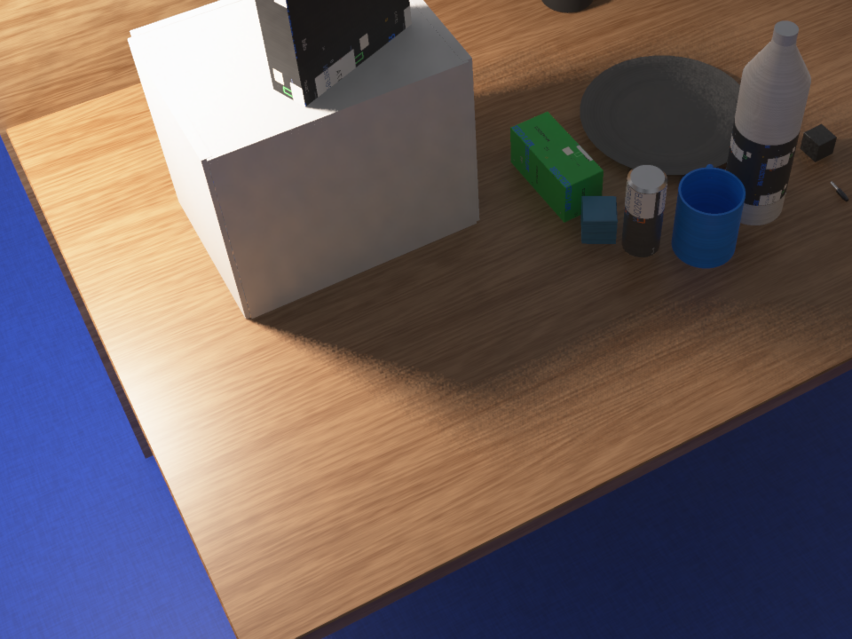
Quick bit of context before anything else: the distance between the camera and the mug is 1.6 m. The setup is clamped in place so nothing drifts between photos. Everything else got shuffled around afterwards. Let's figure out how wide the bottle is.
~0.08 m
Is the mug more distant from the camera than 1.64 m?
no
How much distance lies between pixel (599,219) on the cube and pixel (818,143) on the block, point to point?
~0.35 m
